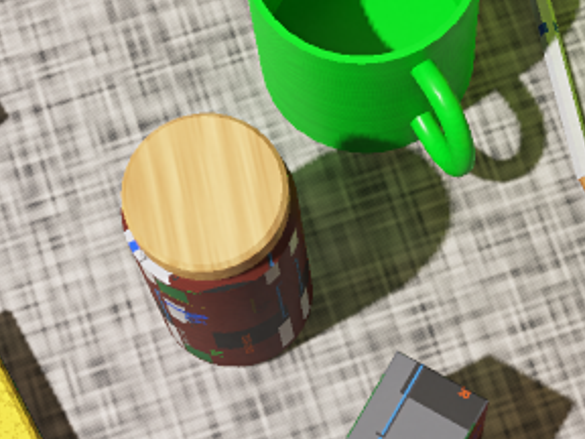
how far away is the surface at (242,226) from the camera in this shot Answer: 67.6 cm
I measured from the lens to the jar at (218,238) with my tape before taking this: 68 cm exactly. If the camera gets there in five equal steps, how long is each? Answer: 13.6 cm
